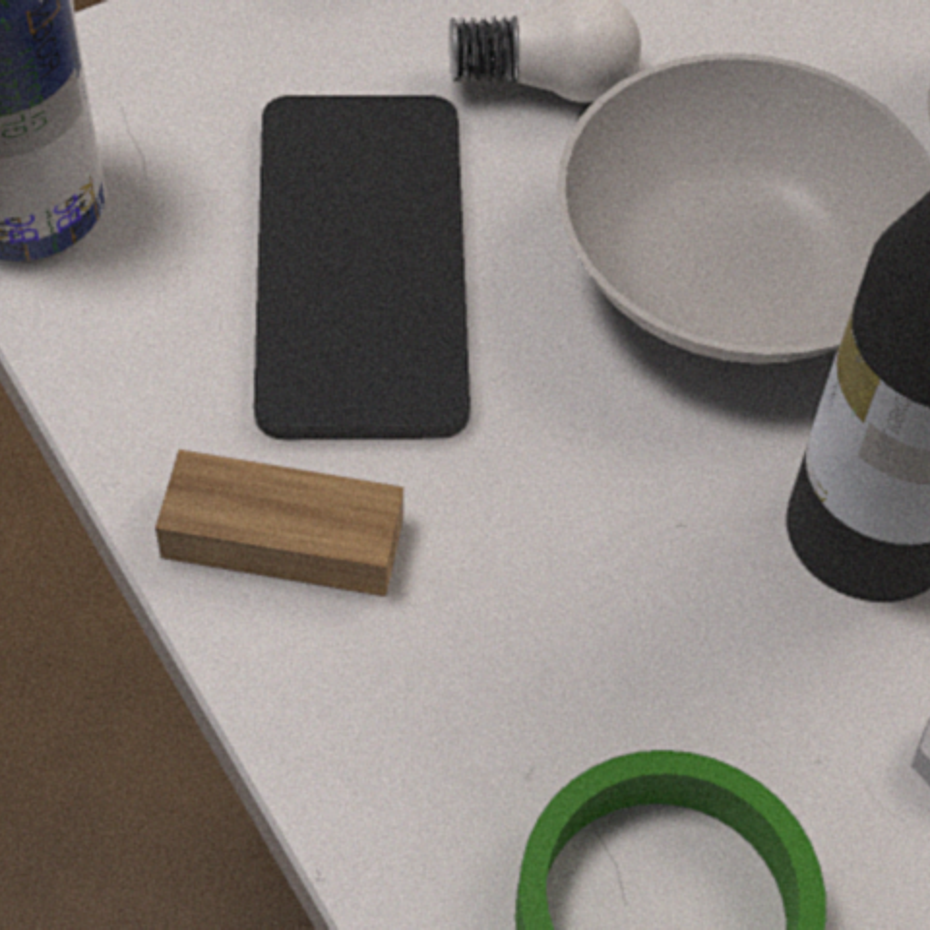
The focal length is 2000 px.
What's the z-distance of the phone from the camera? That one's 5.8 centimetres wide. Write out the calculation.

True size = 5.8 cm (given)
Opposite edges: (258, 267), (464, 267)
Apparent size = 464 − 258 = 206 px
Depth = focal length × true size / apparent size = 2000 × 5.8 / 206 = 56.3 cm
